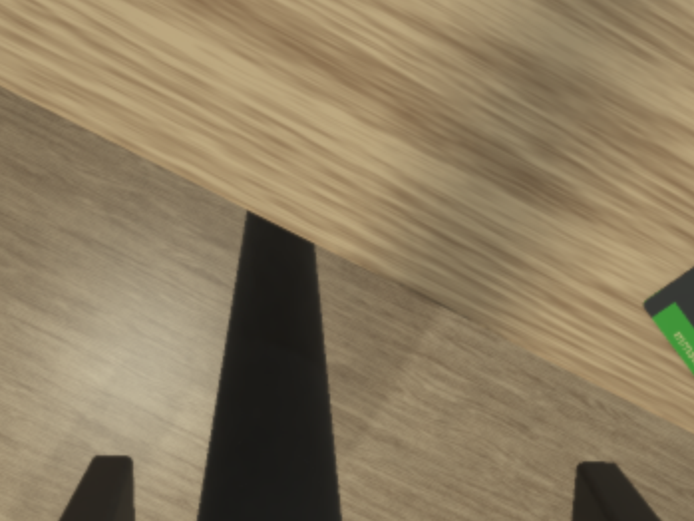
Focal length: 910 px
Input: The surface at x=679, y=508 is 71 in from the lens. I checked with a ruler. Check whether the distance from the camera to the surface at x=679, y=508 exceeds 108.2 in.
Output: no
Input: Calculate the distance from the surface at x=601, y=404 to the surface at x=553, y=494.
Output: 7.9 in
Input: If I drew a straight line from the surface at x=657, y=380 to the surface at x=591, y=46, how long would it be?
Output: 7.6 in
